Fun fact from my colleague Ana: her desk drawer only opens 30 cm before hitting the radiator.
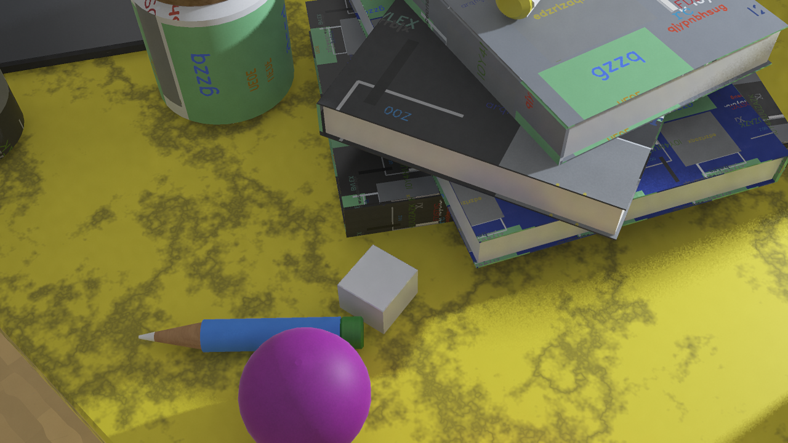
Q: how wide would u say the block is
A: 3.2 cm
